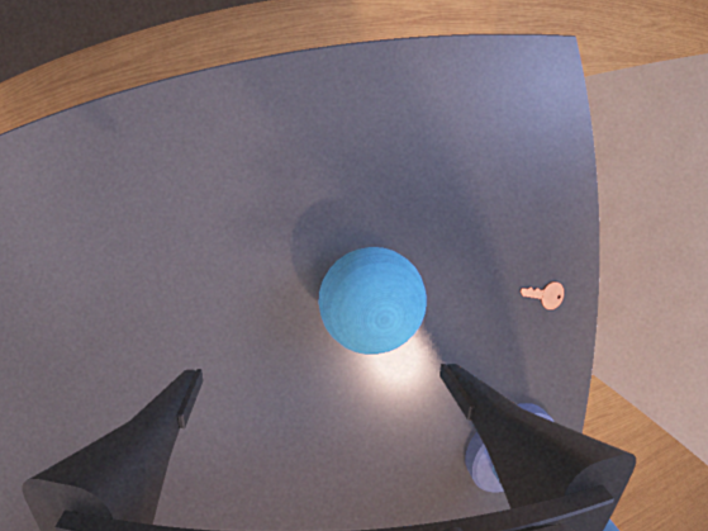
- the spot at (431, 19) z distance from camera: 96.7 cm
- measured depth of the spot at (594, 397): 136.4 cm
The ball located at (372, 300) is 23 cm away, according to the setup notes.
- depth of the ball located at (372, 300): 23 cm
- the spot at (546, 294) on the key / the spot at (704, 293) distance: 38.3 cm
